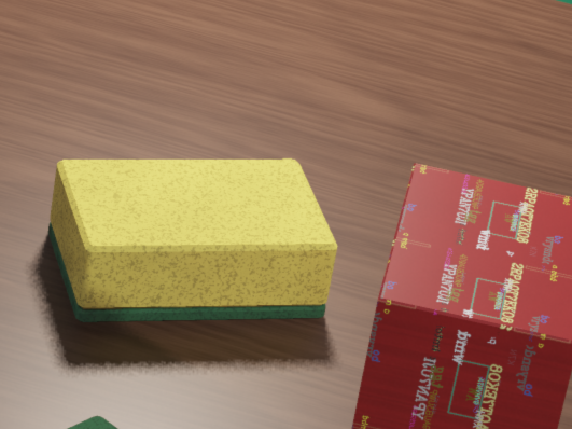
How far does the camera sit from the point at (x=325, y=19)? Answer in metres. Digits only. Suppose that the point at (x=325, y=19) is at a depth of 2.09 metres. 2.09
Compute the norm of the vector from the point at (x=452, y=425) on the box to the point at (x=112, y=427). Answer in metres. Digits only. 0.243
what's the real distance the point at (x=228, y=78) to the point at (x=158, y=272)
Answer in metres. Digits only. 0.305
